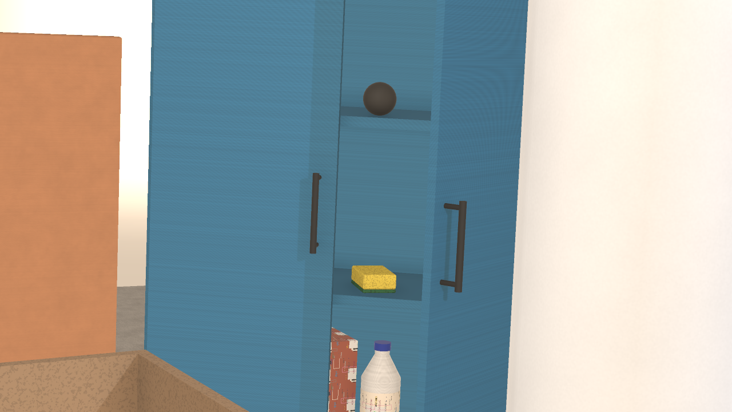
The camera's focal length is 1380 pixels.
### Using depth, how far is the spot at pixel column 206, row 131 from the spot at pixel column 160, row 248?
8.5 inches

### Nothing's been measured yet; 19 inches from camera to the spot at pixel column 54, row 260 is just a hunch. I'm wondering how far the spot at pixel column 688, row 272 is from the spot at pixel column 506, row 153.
71.3 inches

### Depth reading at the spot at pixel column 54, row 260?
156.9 inches

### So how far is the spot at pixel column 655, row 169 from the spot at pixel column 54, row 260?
148.5 inches

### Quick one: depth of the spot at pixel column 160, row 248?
93 inches

